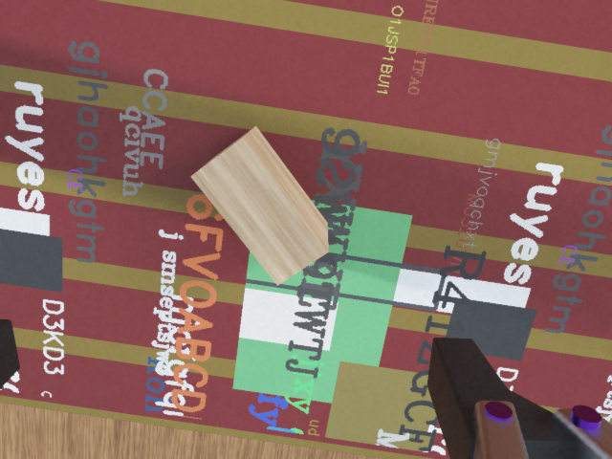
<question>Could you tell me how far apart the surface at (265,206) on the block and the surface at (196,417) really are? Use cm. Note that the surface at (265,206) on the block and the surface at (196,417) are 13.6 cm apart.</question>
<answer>13.6 centimetres</answer>
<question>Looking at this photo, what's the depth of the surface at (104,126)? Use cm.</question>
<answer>approximately 21.5 centimetres</answer>
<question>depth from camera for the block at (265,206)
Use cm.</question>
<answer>approximately 18.4 centimetres</answer>
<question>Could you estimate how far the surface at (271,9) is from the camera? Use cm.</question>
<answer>approximately 19.8 centimetres</answer>
